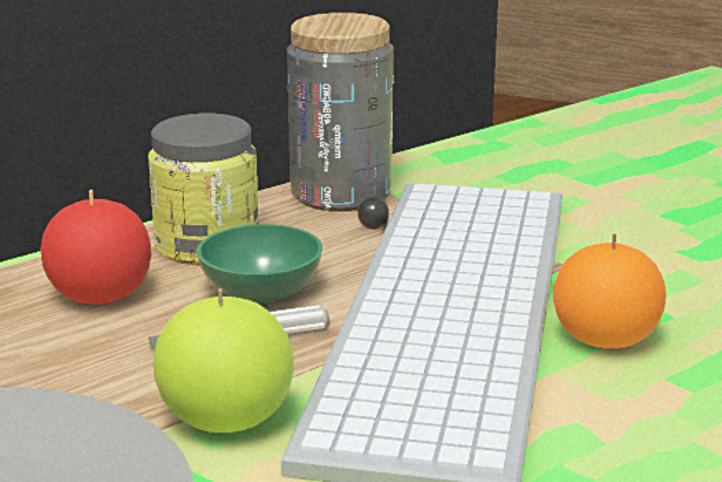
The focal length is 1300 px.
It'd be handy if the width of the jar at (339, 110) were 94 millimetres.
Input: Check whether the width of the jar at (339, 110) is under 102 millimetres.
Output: Yep
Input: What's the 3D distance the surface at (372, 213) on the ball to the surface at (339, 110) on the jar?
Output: 86 millimetres
